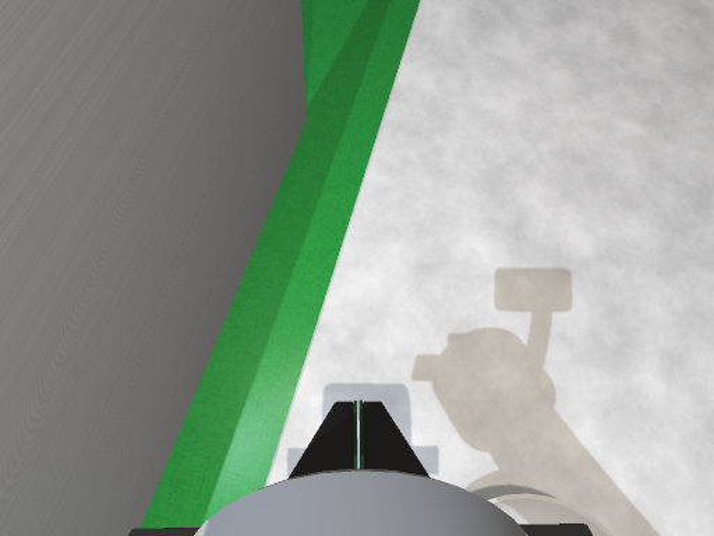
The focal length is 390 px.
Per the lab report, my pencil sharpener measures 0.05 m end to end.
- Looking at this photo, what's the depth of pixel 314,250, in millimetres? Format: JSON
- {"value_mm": 1203}
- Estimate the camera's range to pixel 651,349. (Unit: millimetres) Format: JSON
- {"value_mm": 390}
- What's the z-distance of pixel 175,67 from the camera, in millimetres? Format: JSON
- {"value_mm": 534}
